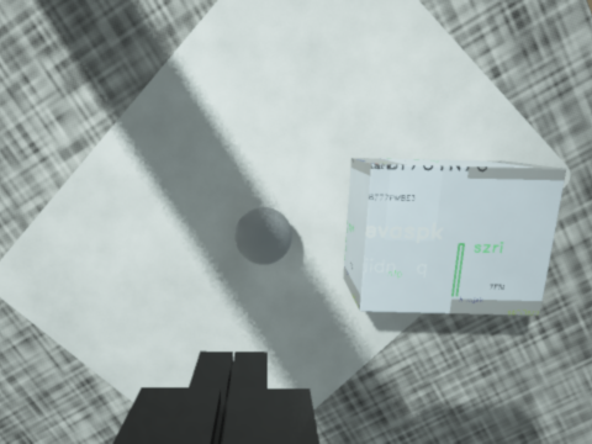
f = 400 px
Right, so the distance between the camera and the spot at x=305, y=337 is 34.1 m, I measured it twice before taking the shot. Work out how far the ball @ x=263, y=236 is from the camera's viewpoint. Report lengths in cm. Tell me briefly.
I'd estimate 27.6 cm.

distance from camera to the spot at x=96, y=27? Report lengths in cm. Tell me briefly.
28.1 cm.

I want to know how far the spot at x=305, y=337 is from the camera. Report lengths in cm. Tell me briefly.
About 34.1 cm, going by the photo. Is 34.1 m a typo?

